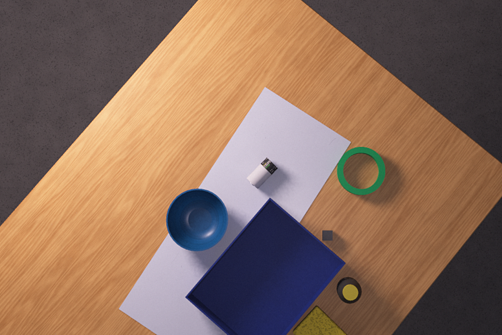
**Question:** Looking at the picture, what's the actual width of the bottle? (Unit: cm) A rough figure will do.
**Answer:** 5cm wide.

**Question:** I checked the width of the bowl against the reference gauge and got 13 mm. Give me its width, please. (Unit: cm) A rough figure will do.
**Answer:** That 13 mm doesn't fit this picture. I'd estimate 13cm.

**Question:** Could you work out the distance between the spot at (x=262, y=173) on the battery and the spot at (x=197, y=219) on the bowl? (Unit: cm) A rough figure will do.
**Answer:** About 17cm.

